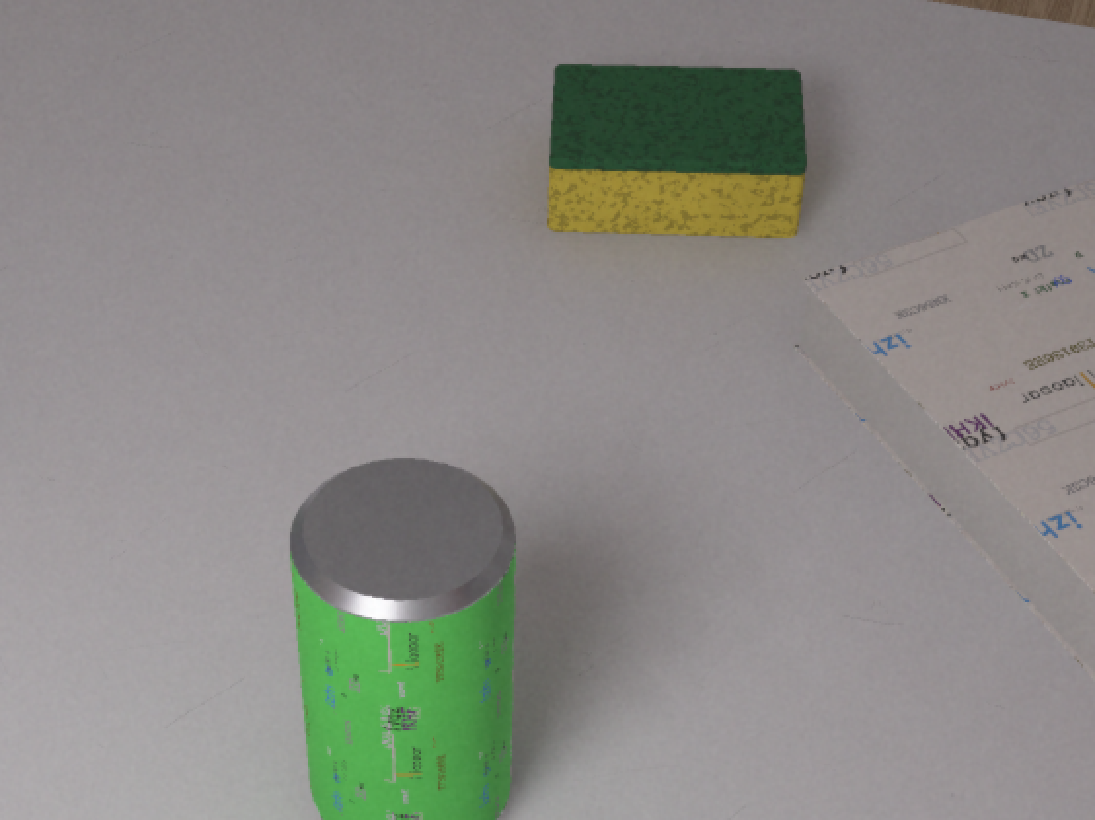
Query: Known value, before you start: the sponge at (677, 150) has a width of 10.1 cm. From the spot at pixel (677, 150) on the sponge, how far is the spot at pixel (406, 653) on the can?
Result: 34.5 cm
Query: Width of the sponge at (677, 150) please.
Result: 10.1 cm wide.
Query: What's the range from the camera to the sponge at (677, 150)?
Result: 92.1 cm.
